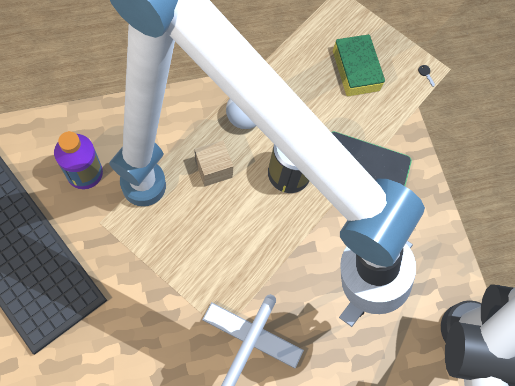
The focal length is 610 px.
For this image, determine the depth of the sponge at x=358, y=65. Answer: Seen from the camera, the sponge at x=358, y=65 lies at a depth of 109.6 cm.
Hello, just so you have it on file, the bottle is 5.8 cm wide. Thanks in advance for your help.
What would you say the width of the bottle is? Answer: The bottle measures 5.8 cm across.
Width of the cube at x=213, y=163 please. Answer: The span of the cube at x=213, y=163 from edge to edge is 5.4 cm.
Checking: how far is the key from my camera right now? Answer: Relative to the camera, the key sits at a depth of 114.7 cm.
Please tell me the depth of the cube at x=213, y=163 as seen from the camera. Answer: The camera is separated from the cube at x=213, y=163 by 100.1 cm.
